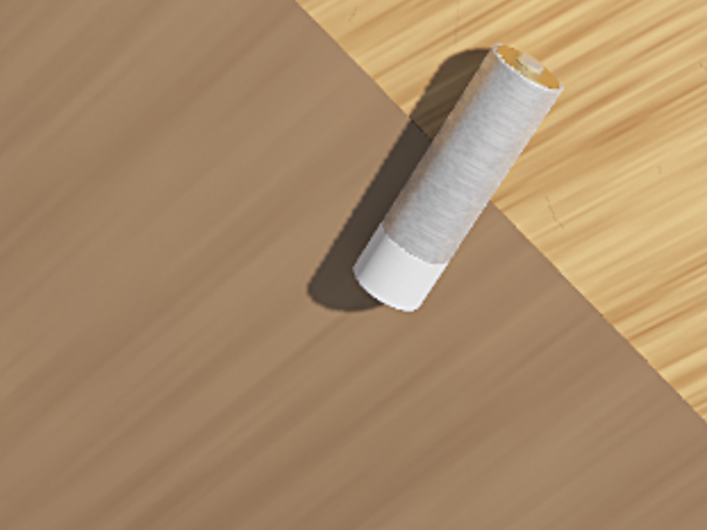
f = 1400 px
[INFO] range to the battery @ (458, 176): 0.244 metres
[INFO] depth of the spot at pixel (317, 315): 0.274 metres
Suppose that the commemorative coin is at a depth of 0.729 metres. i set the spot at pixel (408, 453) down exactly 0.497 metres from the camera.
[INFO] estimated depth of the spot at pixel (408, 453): 0.497 metres
